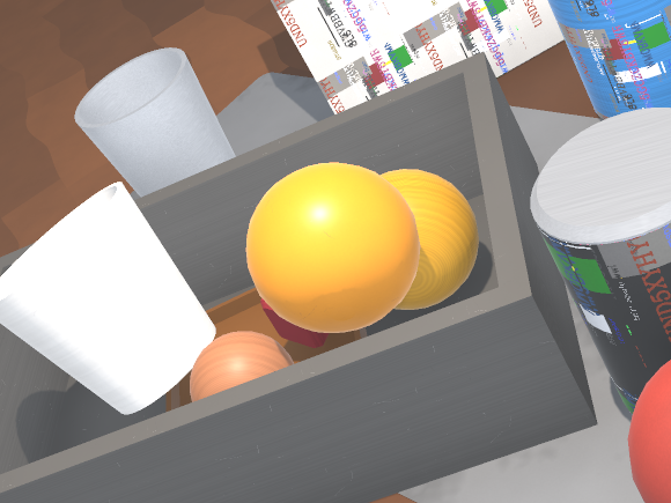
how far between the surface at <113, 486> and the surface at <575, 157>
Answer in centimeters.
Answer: Looks like 23.8 cm.
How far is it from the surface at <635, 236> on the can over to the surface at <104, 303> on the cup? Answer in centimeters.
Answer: I get 24.6 cm.
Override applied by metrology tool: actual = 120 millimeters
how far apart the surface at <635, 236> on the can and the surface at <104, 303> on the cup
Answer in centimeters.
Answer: Straight line: 12 cm.
